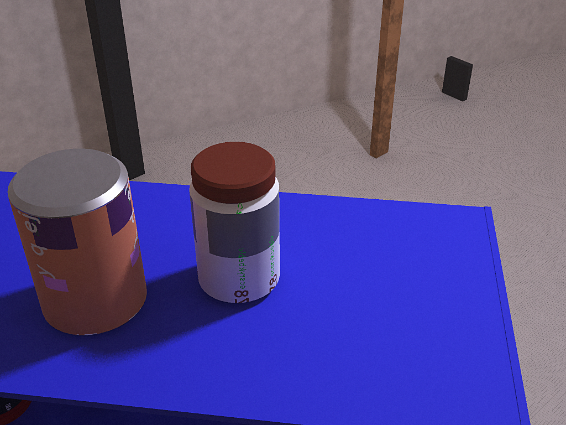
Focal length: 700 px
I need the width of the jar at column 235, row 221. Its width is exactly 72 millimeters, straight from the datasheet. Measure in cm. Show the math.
Actual span ≈ 7.2 cm (your figure)
So the width is 7.2 cm.
